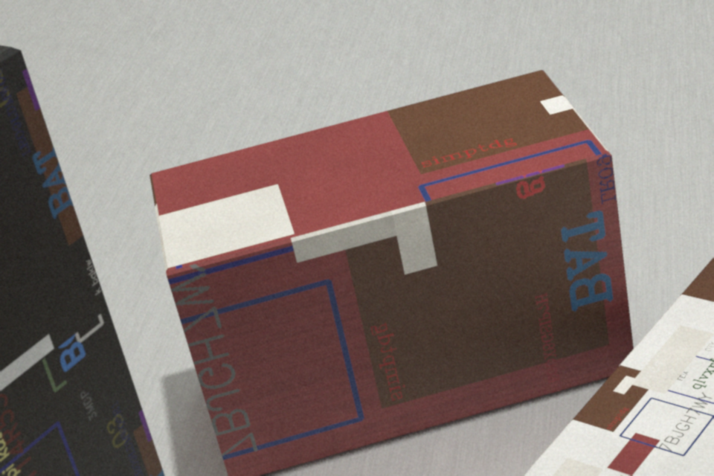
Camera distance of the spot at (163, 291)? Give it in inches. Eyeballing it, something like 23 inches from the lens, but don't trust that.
Around 20.7 inches.
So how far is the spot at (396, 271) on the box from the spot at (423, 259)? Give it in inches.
About 0.3 inches.
